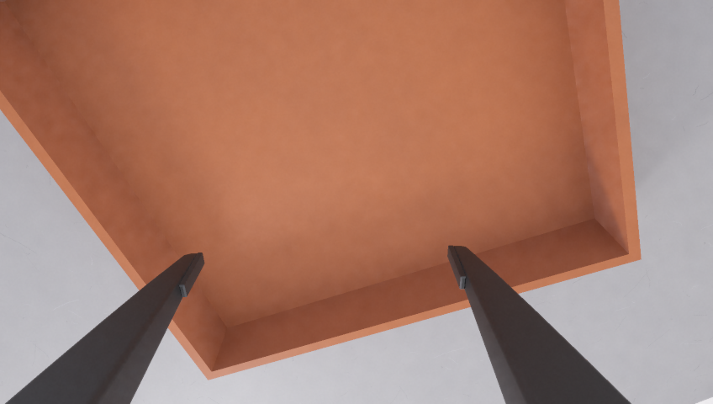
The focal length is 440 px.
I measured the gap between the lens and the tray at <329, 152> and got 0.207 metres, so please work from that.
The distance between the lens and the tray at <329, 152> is 0.207 metres.
